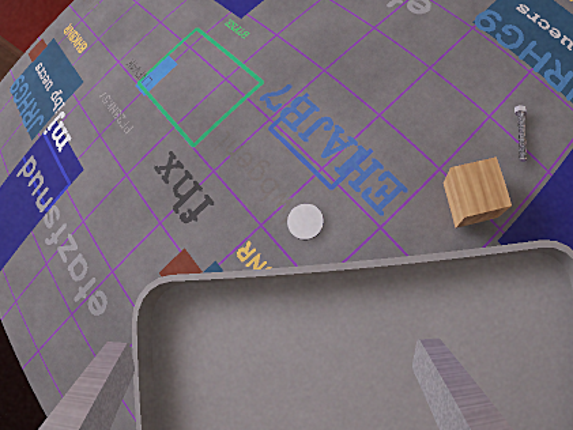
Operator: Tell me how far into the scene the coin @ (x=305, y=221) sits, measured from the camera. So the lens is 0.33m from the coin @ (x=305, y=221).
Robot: 0.33m
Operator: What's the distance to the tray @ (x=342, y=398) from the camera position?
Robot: 0.288m
